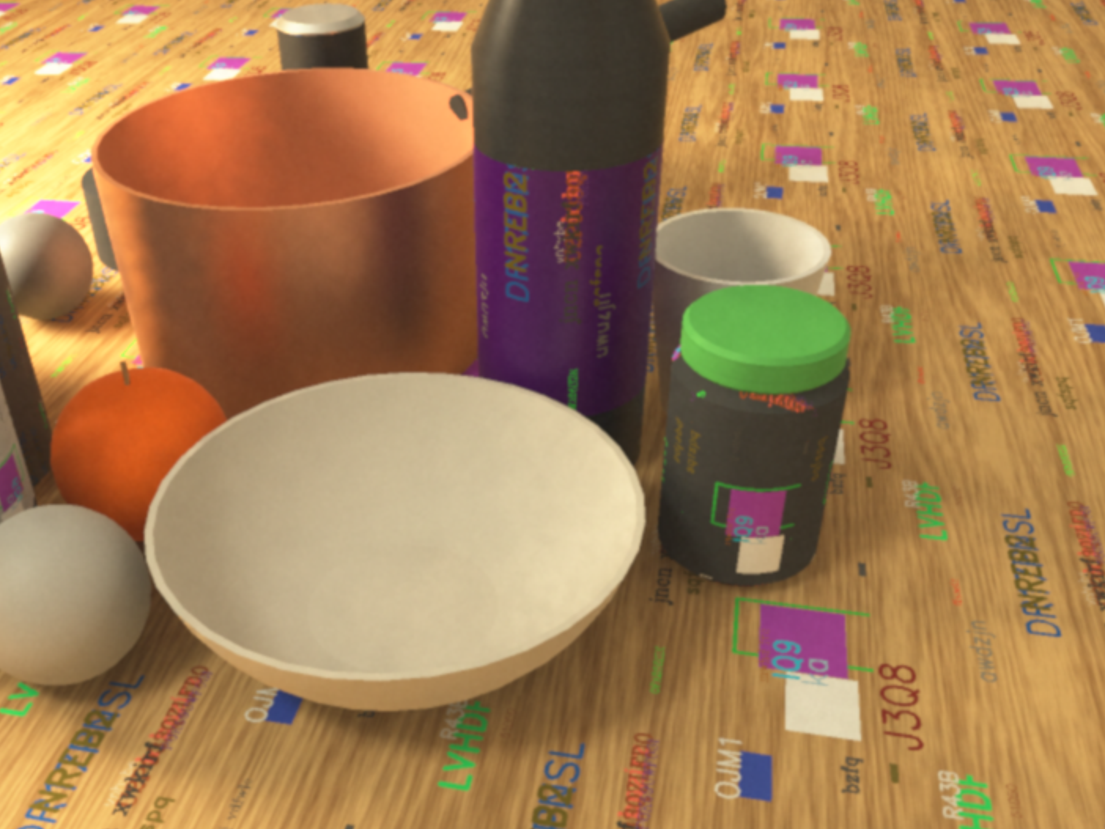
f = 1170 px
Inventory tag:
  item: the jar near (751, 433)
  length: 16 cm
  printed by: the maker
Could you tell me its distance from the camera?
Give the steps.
Actual size = 16.0 cm (from the question)
Opposite edges: (736, 586), (770, 286)
Size in pixels = √((770 − 736)² + (586 − 286)²) = 302 px
Depth = focal length × actual size ÷ size in pixels = 1170 × 16.0 ÷ 302 = 62.0 cm
